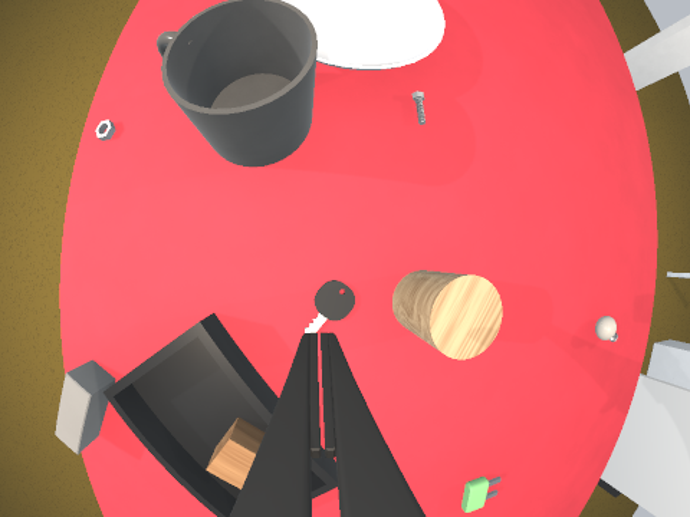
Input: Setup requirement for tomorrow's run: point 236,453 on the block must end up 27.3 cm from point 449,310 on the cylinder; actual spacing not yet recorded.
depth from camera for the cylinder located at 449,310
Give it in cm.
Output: 15.2 cm
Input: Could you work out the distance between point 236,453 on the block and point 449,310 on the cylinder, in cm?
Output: 16.9 cm
